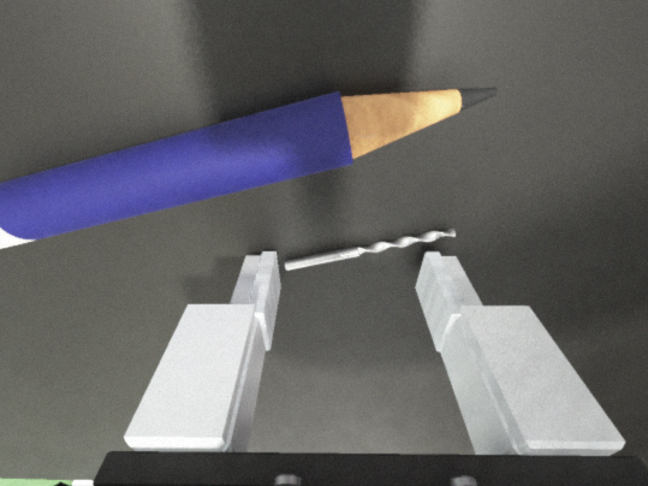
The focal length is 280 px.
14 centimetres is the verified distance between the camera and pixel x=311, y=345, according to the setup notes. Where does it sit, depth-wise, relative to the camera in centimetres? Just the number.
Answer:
14
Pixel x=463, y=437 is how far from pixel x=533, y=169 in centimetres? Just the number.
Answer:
26
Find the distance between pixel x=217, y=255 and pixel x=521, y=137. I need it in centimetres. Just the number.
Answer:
9.8
